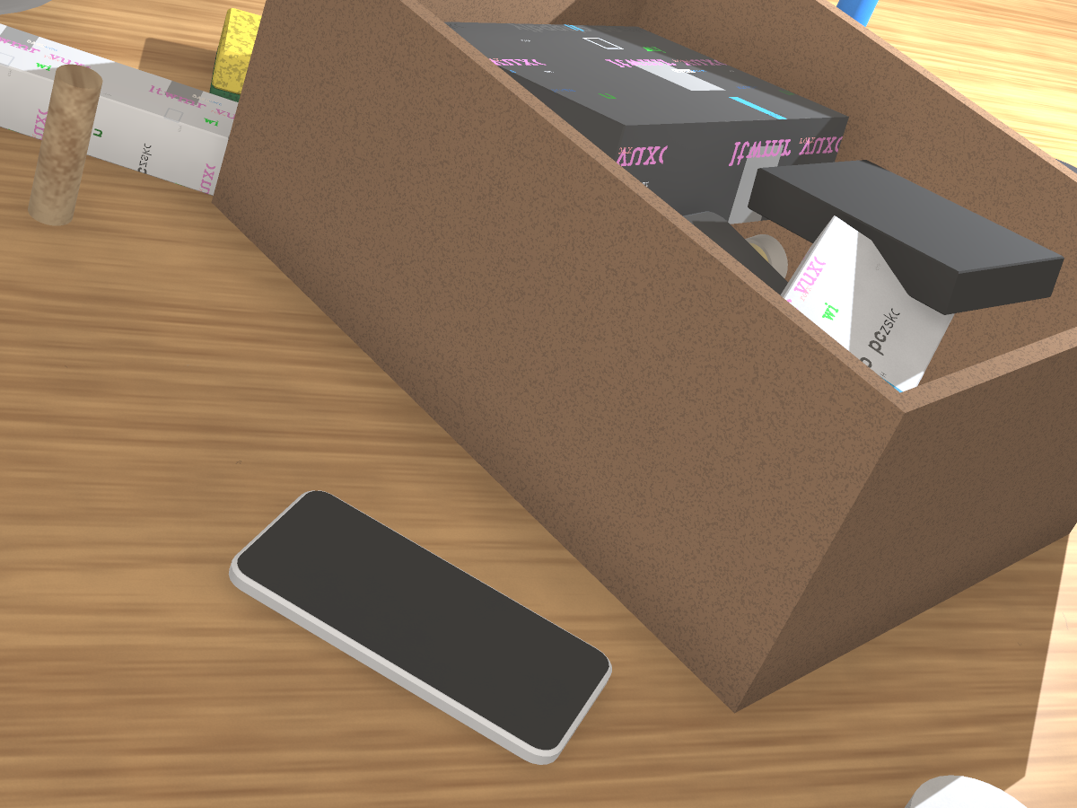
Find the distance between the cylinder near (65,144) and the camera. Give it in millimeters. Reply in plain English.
879 mm or so.
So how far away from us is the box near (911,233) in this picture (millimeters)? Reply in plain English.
Looks like 875 mm.
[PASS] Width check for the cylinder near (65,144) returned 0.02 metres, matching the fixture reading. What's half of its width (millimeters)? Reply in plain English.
That comes to 10 mm.
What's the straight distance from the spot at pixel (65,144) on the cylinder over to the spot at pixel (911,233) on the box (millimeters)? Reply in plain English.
It comes to 382 mm.
